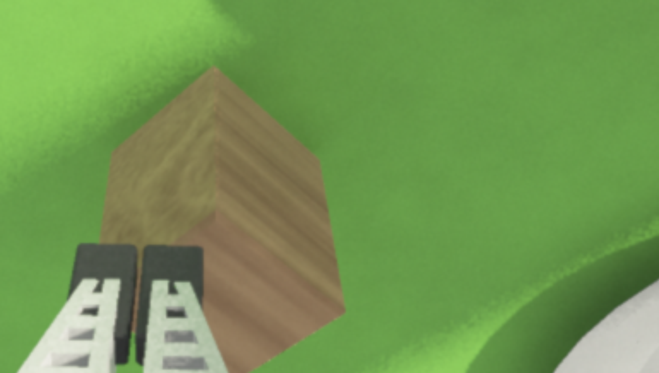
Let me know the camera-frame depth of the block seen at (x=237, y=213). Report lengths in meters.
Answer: 0.158m
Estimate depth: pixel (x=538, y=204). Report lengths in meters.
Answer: 0.228m
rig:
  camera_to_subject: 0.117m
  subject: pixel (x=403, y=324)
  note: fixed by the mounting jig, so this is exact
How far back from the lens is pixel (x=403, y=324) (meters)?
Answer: 0.117m
